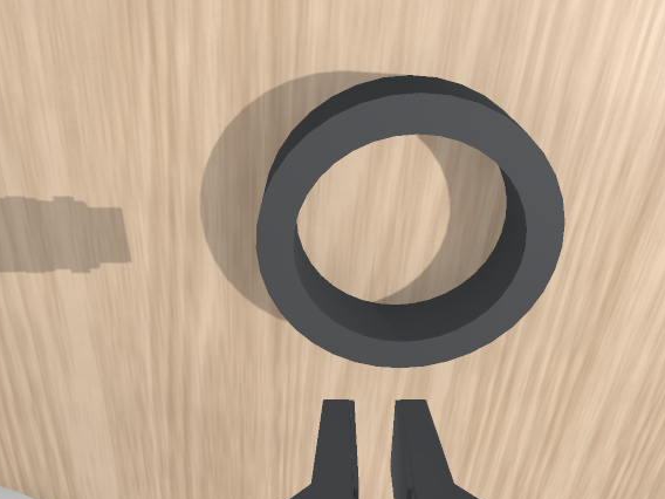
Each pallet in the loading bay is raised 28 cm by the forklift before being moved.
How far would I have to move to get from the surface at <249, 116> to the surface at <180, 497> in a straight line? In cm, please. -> 19 cm
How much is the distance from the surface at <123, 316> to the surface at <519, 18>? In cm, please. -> 18 cm
